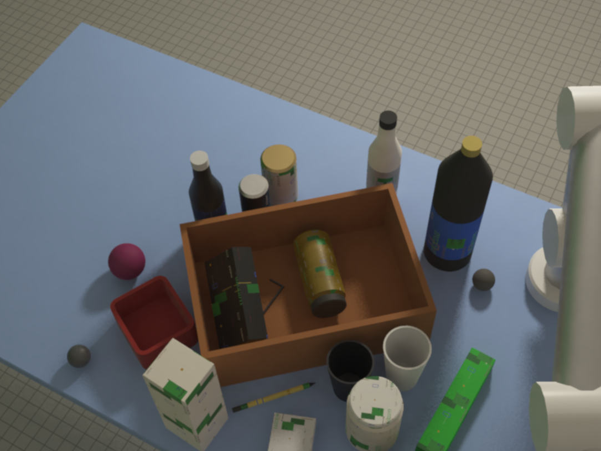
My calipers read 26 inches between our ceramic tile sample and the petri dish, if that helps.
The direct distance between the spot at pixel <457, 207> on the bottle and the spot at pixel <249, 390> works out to 18 inches.
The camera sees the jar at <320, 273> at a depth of 57 inches.
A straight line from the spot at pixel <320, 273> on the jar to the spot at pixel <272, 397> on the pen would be 9 inches long.
